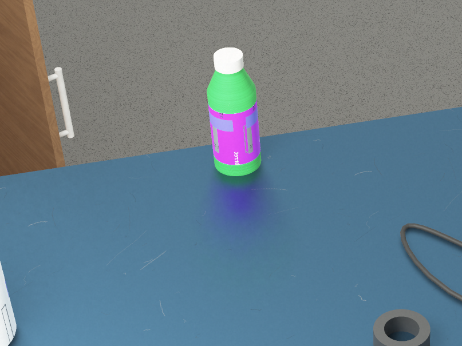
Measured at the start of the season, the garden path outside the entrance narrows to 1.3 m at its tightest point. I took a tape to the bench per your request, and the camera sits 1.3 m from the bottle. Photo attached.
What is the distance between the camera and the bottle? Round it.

1.3 m

